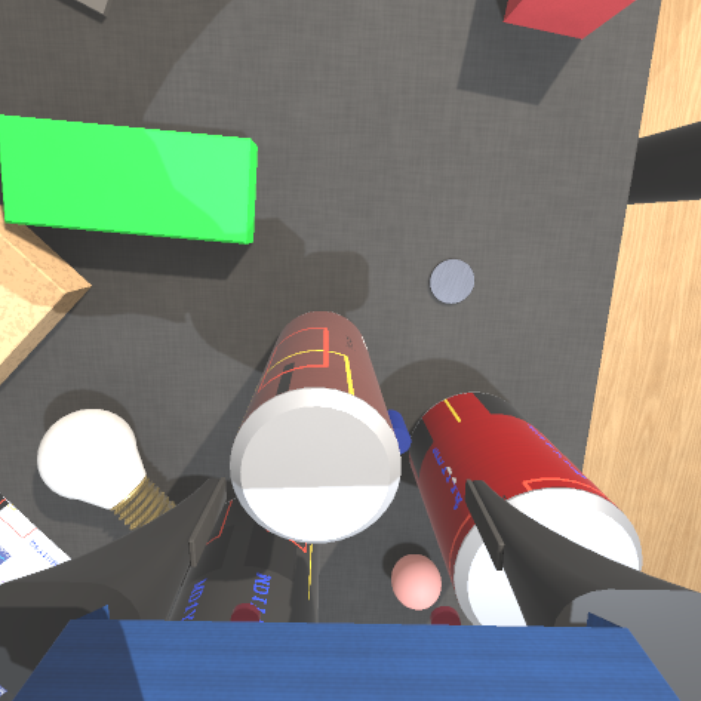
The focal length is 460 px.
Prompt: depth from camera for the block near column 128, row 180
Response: Approximately 214 mm

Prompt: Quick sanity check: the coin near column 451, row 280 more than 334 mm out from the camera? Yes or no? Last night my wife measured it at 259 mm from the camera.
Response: No

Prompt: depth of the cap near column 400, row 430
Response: Approximately 255 mm

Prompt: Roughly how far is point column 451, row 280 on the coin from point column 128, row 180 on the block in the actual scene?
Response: Approximately 175 mm

